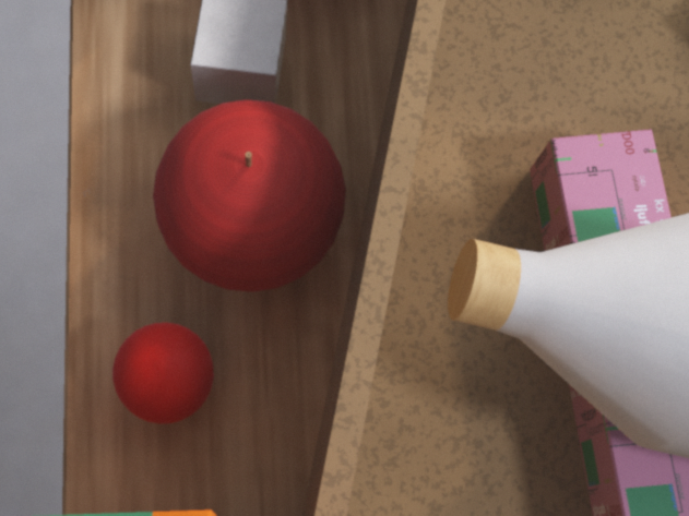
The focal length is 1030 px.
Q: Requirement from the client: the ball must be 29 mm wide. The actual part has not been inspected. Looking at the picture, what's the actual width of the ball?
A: 41 mm
